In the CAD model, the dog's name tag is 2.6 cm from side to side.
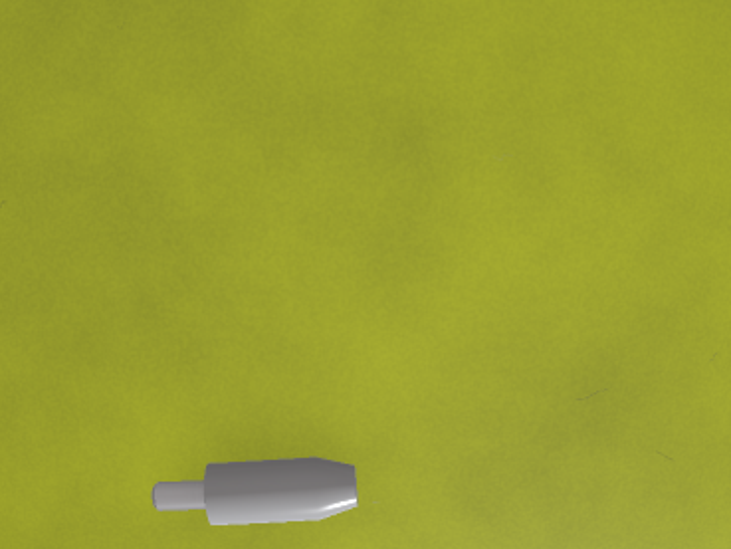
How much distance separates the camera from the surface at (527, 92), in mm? The depth is 144 mm.
